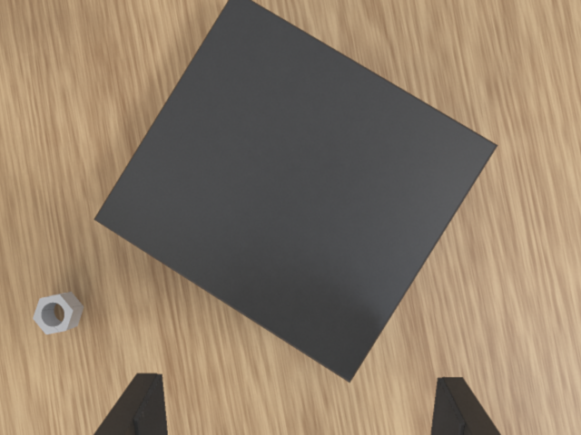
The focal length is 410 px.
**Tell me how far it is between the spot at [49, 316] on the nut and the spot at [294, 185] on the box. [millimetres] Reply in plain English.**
About 102 millimeters, straight-line.

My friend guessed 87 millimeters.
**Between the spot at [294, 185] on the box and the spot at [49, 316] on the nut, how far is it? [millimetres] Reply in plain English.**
Just about 102 millimeters.

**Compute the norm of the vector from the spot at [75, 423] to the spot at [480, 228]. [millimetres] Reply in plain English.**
It's about 161 millimeters.

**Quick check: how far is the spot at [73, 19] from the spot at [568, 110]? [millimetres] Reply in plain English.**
Somewhere around 182 millimeters.

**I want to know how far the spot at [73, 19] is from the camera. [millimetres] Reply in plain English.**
It's roughly 153 millimeters from the lens.

